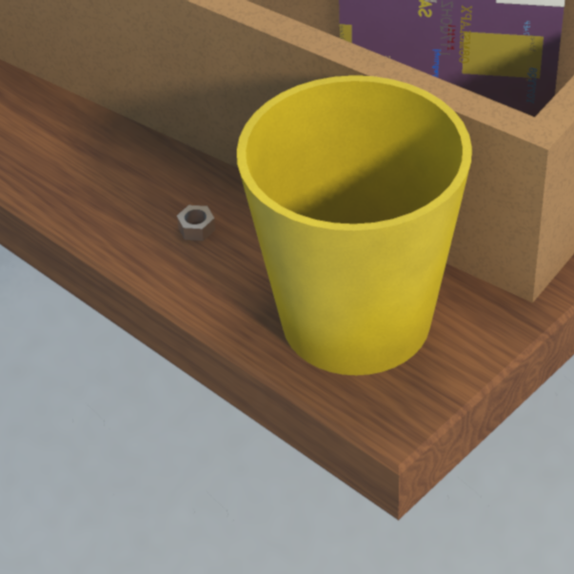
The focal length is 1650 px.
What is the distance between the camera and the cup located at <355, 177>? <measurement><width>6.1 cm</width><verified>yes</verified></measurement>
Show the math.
Actual span ≈ 6.1 cm (as stated)
Opposite edges: (247, 197), (448, 247)
Apparent span = √((448 − 247)² + (247 − 197)²) = 207 px
Depth = focal length × actual span ÷ apparent span = 1650 × 6.1 ÷ 207 = 48.6 cm
